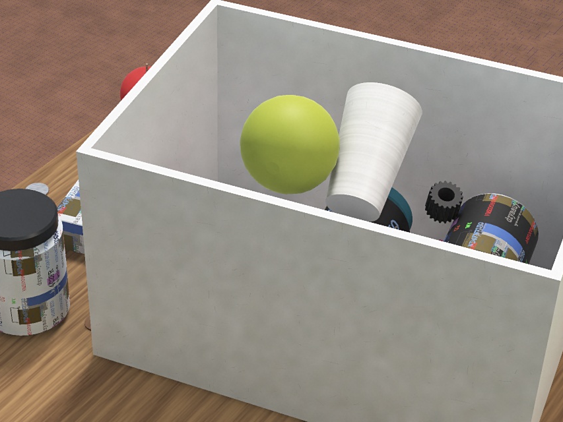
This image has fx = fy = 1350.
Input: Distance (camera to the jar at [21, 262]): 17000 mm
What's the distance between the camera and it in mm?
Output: That 17000 mm doesn't fit this picture. I'd estimate 1137 mm.
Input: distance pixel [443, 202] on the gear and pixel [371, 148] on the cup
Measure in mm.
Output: 97 mm
